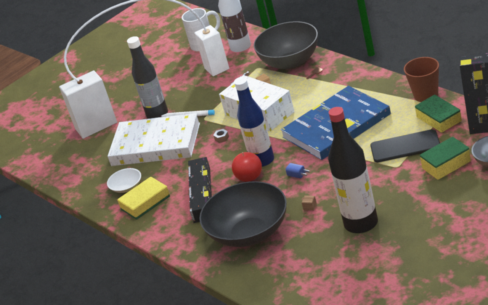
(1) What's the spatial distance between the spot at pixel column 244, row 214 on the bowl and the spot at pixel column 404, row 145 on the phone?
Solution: around 0.41 m
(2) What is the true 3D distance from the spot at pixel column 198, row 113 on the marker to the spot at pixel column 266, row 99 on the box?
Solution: around 0.21 m
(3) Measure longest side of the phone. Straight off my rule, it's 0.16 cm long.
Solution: That 0.16 cm doesn't fit this picture. I'd estimate 0.16 m.
